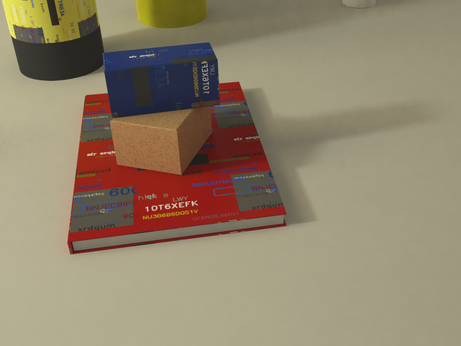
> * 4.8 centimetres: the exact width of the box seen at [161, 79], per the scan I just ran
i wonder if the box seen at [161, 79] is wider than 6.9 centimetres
no
